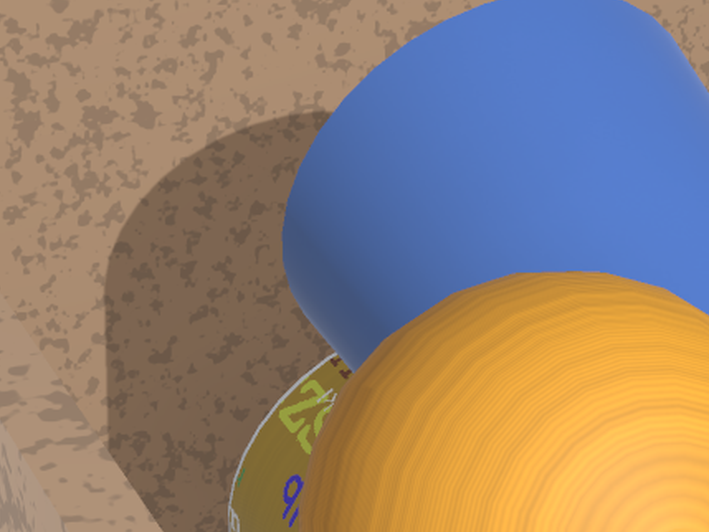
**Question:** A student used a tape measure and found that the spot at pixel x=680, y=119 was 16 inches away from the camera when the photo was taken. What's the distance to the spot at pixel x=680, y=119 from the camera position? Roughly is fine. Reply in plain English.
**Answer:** 16 inches, as you mentioned.

